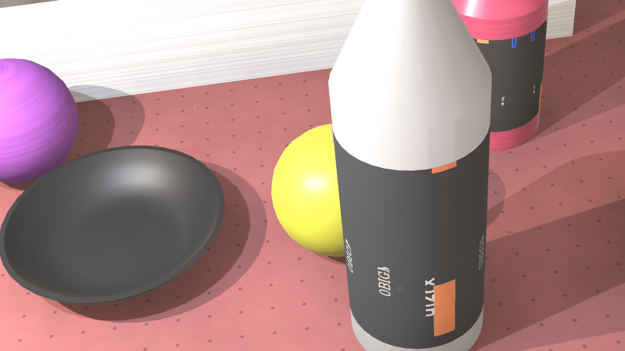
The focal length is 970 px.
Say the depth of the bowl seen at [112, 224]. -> 551 millimeters
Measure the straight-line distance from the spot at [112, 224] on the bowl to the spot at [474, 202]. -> 233 millimeters
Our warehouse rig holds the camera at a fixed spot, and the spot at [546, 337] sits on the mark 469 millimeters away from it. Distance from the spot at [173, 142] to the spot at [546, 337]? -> 264 millimeters
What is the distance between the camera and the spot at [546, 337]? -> 469 millimeters
